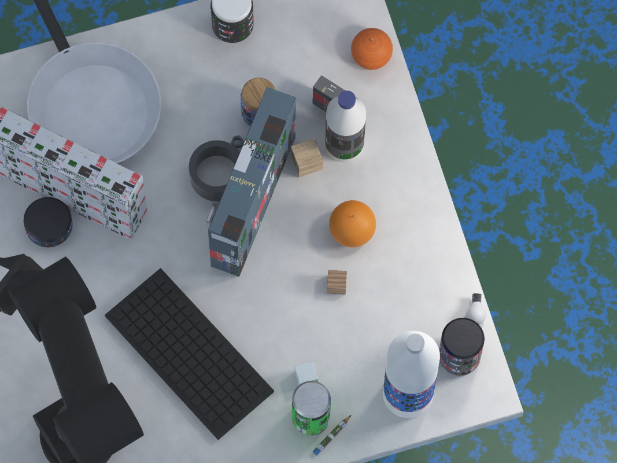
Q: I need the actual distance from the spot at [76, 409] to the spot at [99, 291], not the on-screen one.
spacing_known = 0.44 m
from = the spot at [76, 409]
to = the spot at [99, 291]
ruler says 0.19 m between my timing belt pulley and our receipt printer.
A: 0.44 m
